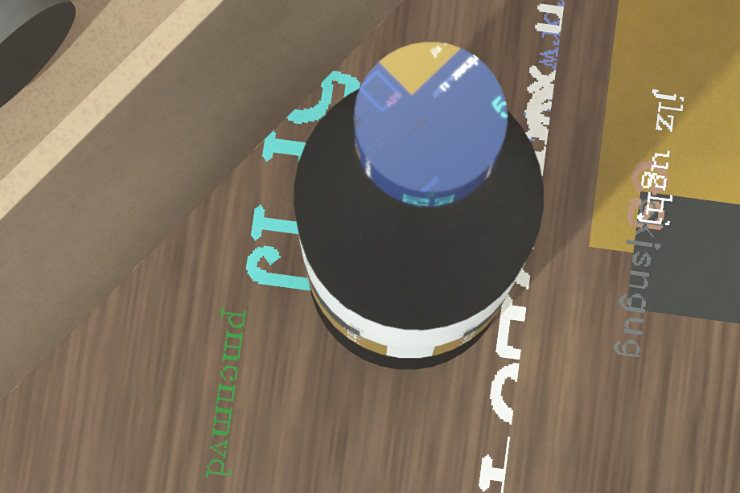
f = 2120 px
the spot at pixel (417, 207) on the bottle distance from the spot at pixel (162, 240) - 22 cm.
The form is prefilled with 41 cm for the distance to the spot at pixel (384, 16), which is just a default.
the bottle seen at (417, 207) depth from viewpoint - 44 cm.
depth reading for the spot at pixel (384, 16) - 65 cm.
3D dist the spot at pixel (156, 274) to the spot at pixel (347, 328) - 9 cm.
